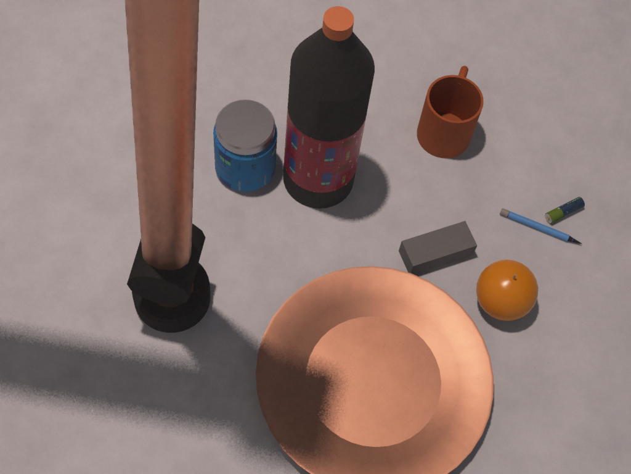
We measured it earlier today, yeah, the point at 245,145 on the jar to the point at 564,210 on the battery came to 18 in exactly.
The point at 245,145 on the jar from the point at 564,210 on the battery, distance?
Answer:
18 in
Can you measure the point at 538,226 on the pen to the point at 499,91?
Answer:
9.2 in
